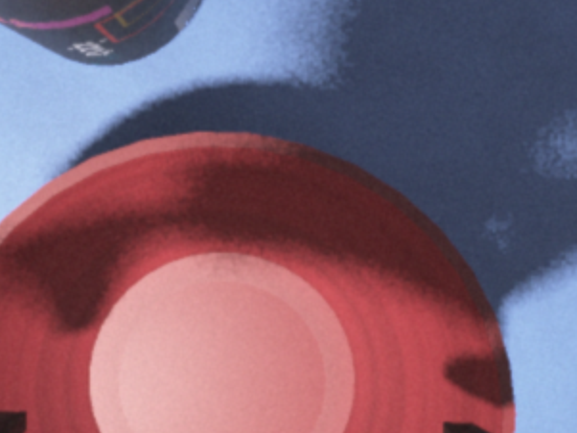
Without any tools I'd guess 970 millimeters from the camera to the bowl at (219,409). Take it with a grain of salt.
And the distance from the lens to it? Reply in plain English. Around 189 millimeters.
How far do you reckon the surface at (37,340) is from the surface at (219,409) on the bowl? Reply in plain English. Close to 52 millimeters.
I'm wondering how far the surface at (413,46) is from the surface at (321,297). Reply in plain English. My estimate is 71 millimeters.
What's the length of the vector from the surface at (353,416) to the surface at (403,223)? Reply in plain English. Roughly 64 millimeters in a straight line.
